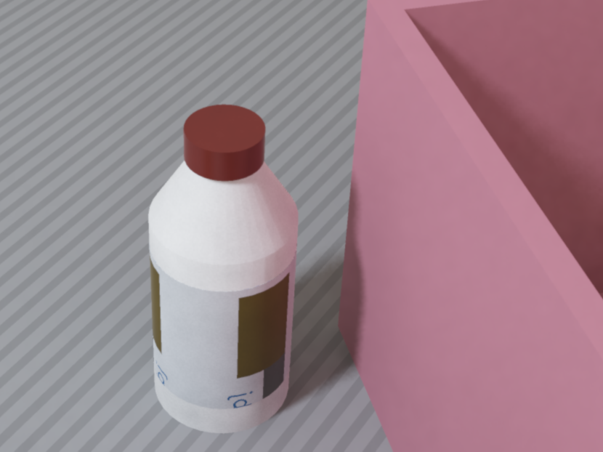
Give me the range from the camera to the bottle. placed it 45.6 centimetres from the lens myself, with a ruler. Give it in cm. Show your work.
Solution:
Distance = 45.6 cm, as given
Answer: 45.6 cm
